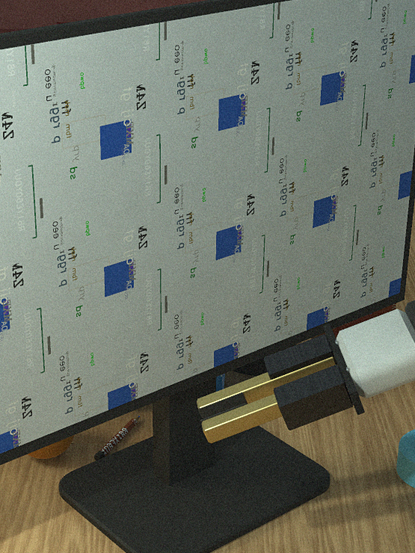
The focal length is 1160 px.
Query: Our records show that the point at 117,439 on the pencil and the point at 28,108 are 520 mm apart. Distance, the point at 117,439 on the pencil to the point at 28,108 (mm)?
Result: 520 mm
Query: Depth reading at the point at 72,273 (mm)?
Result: 1083 mm
